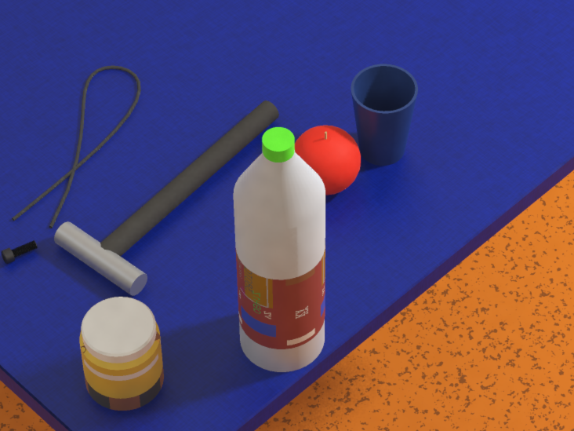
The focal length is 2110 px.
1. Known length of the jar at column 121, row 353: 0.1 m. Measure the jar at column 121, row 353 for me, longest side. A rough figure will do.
0.1 m
